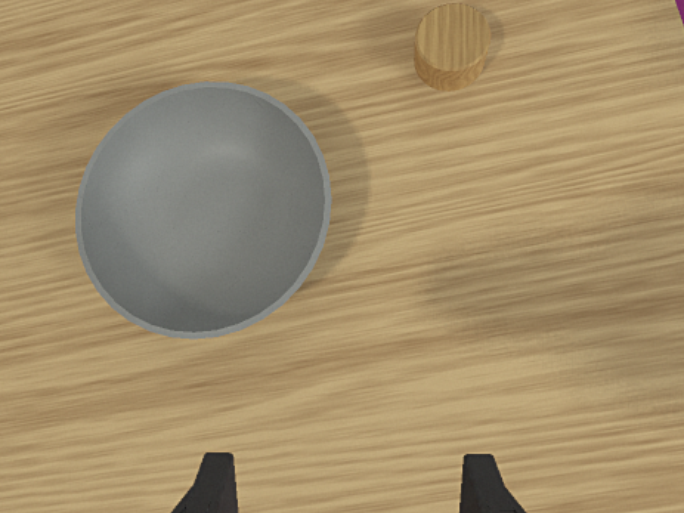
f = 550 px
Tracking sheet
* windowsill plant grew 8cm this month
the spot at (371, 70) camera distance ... 29cm
